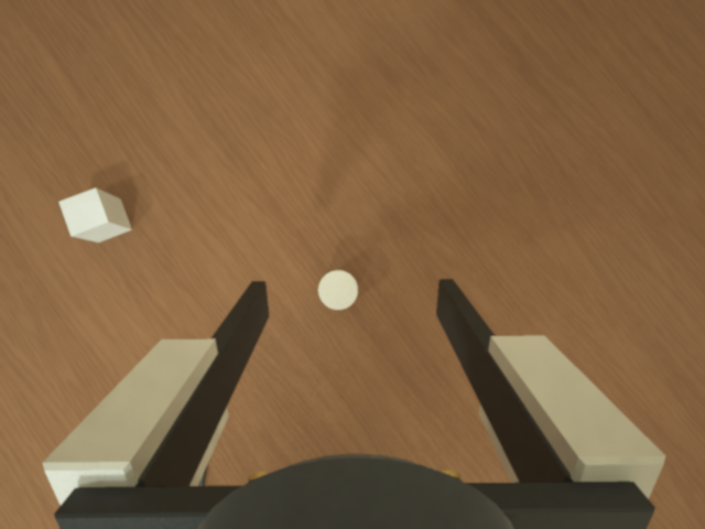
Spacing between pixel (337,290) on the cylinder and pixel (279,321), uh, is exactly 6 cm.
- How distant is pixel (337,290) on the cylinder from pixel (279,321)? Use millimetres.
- 60 mm
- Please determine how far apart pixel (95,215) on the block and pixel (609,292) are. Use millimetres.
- 405 mm
